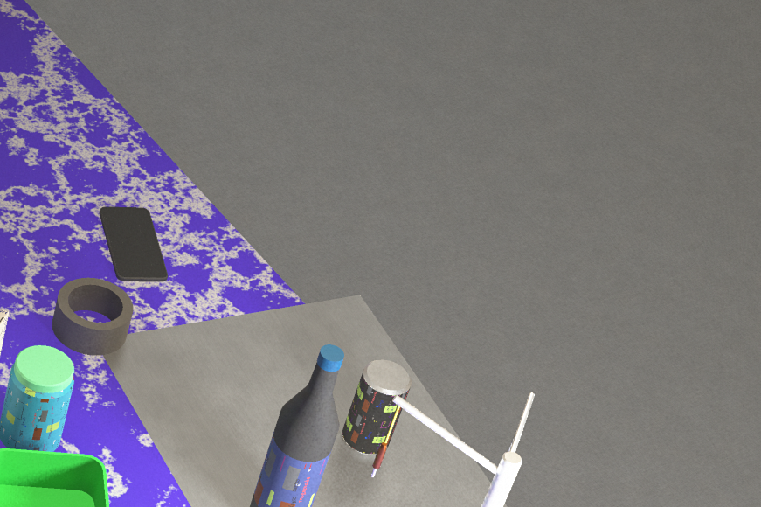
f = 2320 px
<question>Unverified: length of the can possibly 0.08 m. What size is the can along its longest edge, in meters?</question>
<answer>Looks like 0.13 m.</answer>
